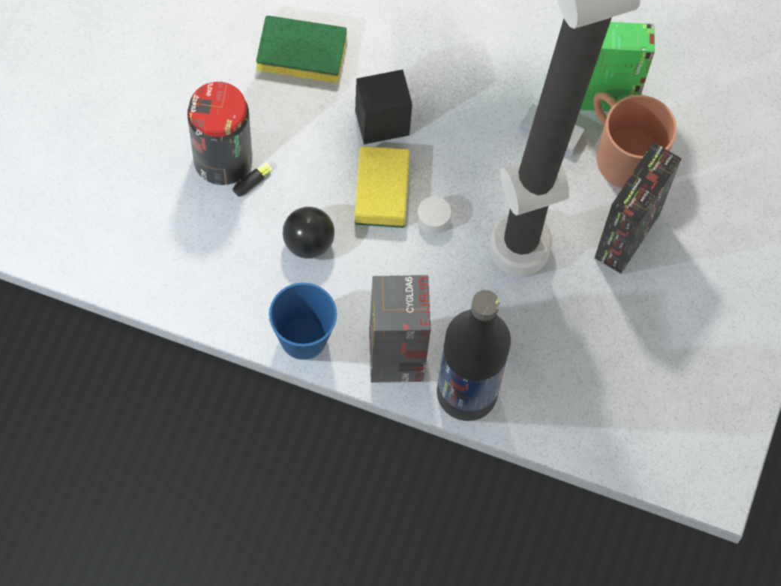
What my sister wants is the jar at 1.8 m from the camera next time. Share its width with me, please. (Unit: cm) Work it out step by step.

Depth ≈ 243.1 cm
Opposite edges: (190, 136), (249, 129)
Size in the image = sqrt((249 - 190)^2 + (136 - 129)^2) = 59 px
Focal length ≈ 1960 px
Actual size = depth * size in the image / focal length = 243.1 * 59 / 1960 = 7.3 cm
